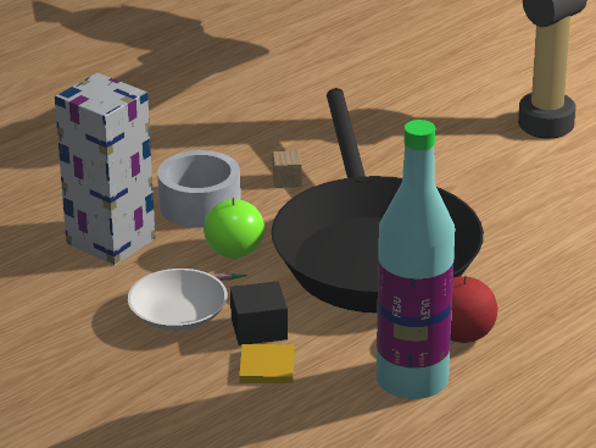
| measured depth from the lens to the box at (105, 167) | 2.2 m |
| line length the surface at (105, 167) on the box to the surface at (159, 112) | 0.4 m |
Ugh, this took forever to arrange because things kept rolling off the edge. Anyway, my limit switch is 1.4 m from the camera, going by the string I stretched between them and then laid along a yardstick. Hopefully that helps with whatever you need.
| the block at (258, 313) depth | 2.1 m |
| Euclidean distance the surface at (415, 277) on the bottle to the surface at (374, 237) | 0.3 m |
